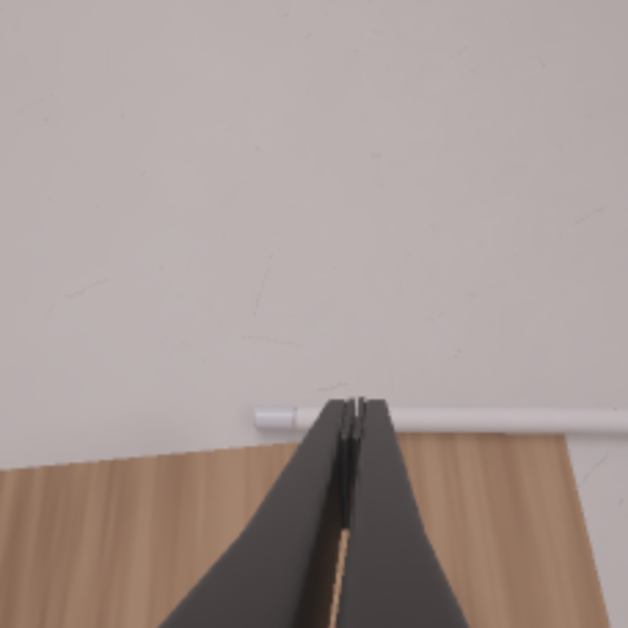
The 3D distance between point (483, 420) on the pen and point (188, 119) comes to 16 cm.
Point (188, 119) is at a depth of 26 cm.
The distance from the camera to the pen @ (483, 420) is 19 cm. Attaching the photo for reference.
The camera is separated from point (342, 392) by 21 cm.
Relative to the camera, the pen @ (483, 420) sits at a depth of 19 cm.
